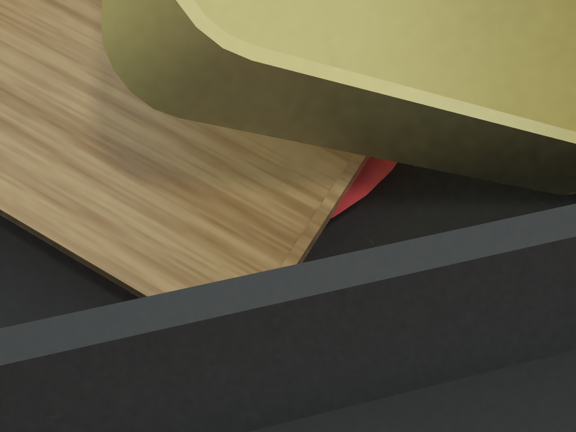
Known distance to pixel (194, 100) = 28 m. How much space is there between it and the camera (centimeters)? It looks closer to 28.4 cm, so I'd double-check that 28 m.
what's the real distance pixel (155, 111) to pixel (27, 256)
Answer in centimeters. Approx. 10.5 cm
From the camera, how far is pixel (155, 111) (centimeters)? Approx. 40.5 cm
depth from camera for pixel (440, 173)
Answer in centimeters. Approx. 43 cm
